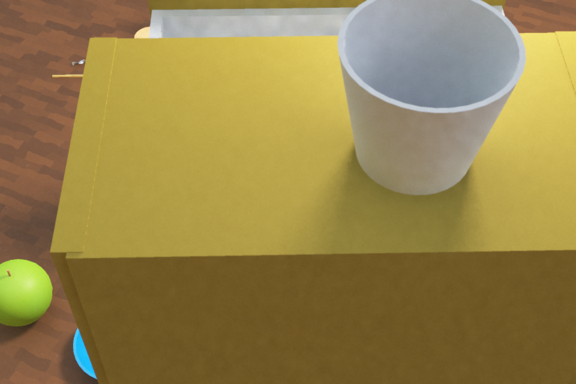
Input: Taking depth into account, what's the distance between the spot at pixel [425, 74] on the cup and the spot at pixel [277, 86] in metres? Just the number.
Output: 0.089
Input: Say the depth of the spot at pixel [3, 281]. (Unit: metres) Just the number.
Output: 0.918
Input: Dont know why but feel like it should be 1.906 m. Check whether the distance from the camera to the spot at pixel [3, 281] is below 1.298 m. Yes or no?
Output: yes
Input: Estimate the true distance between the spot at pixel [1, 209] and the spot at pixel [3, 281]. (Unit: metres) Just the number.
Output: 0.172
